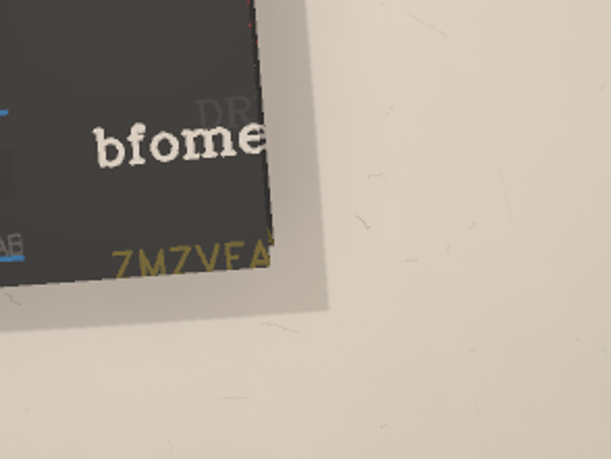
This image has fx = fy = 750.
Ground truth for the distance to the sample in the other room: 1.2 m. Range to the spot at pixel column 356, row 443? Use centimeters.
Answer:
22 cm
